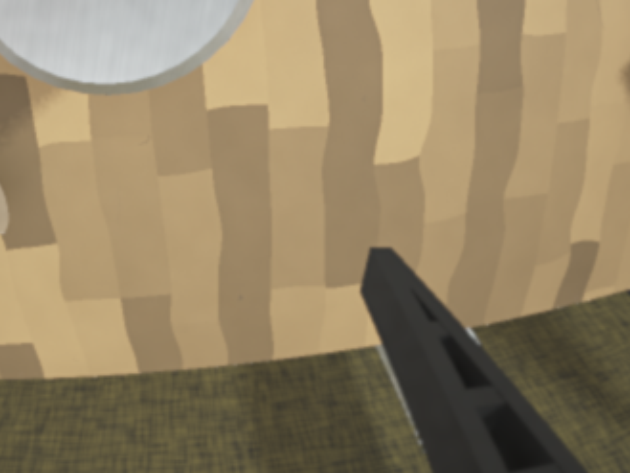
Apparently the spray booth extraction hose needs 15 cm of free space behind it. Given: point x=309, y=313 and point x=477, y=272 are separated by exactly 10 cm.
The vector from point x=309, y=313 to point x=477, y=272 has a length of 10 cm.
